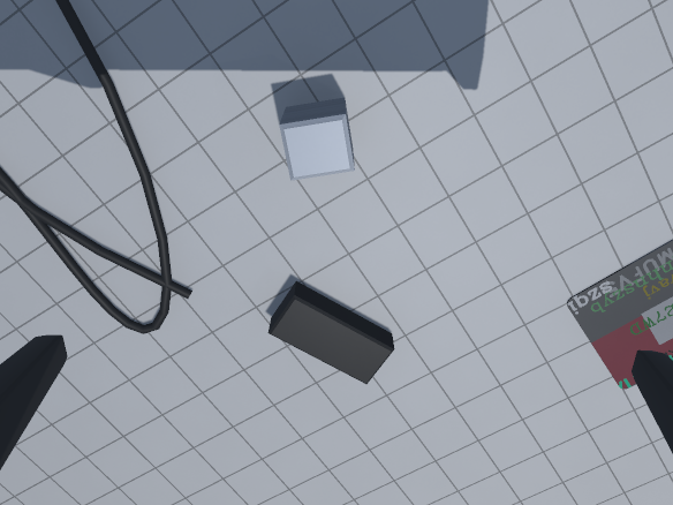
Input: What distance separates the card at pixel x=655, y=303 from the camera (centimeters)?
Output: 24.5
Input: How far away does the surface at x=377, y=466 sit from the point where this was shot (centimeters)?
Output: 28.2
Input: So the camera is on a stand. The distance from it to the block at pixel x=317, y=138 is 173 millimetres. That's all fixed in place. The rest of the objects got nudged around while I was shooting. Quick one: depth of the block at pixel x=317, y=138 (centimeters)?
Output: 17.3
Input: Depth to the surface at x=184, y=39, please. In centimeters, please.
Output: 18.7
